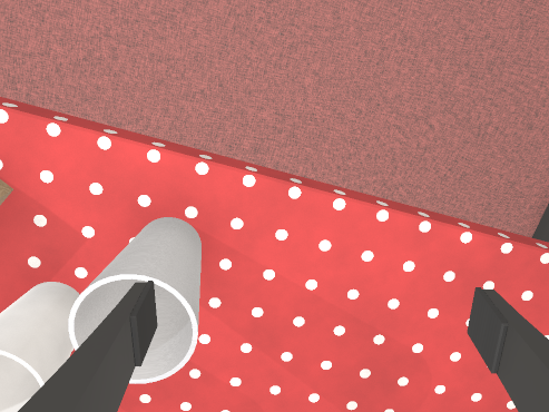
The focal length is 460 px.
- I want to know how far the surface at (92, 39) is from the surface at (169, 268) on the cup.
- Just about 93 cm.
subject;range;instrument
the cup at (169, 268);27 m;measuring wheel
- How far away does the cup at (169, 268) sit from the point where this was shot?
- That 27 m doesn't fit this picture. I'd estimate 27 cm.
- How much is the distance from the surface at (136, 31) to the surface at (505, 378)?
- About 107.7 cm, straight-line.
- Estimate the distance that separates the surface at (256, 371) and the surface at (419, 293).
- The distance is about 15.7 cm.
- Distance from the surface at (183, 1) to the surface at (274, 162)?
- It comes to 42.3 cm.
